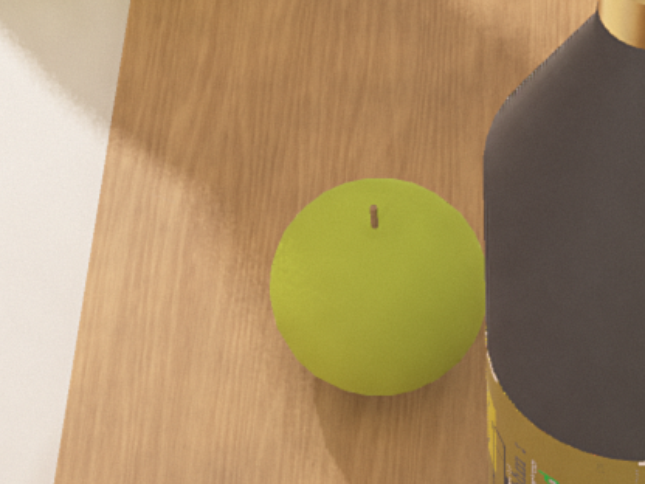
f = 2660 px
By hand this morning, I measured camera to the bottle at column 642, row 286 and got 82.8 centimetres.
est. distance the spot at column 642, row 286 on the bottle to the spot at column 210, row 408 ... 36.6 centimetres.
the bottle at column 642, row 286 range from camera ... 82.8 centimetres.
